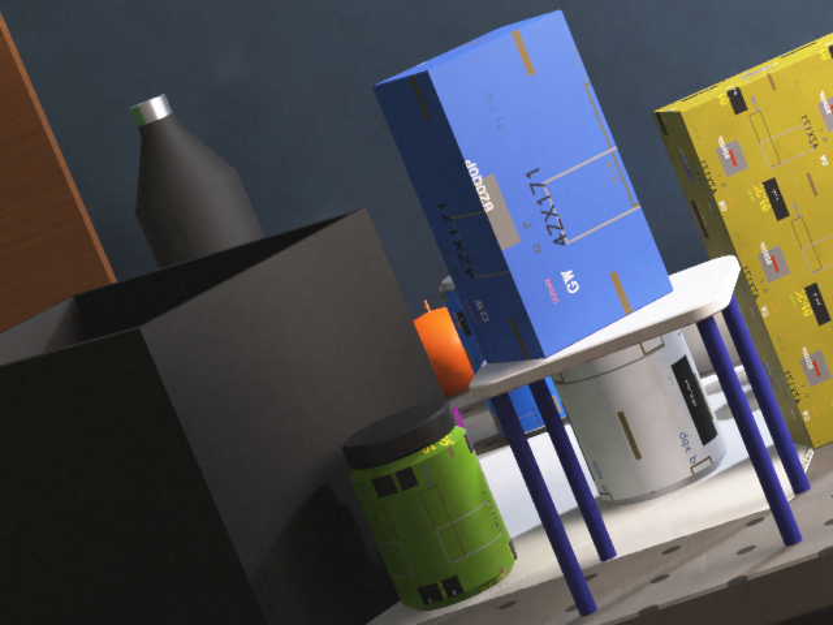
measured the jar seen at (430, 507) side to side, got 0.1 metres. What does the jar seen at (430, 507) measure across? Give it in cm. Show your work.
Actual size ≈ 10.0 cm (your figure)
There's nothing to calculate: the width is 10.0 cm.
